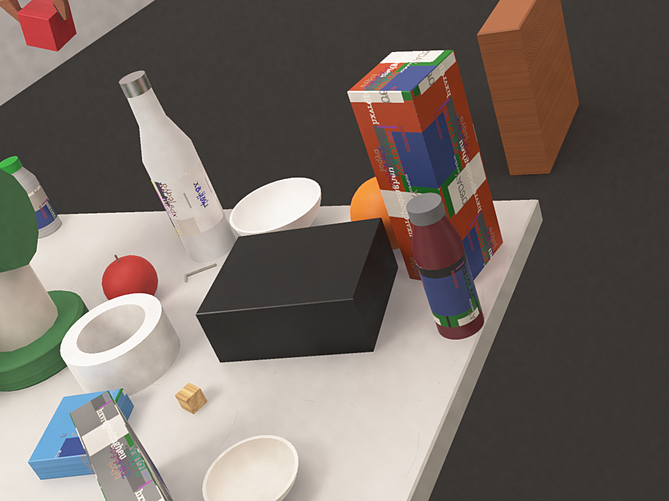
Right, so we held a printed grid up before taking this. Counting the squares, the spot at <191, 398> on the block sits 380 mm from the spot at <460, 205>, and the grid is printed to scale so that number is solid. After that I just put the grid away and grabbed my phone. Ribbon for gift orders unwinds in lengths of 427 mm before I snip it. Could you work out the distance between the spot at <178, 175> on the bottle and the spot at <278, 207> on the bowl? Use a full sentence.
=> Measured point to point, the spot at <178, 175> on the bottle and the spot at <278, 207> on the bowl are 177 mm apart.
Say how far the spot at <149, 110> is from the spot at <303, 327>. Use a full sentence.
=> The Euclidean distance from the spot at <149, 110> to the spot at <303, 327> measures 390 mm.
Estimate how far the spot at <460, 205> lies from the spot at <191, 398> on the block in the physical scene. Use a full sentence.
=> A straight line from the spot at <191, 398> on the block to the spot at <460, 205> would be 380 mm long.
